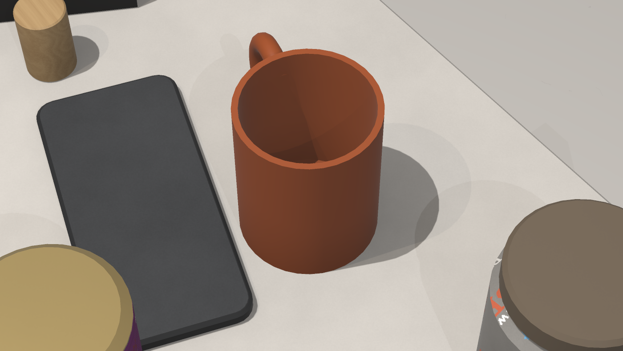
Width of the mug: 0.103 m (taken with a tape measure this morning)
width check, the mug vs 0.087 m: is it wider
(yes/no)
yes
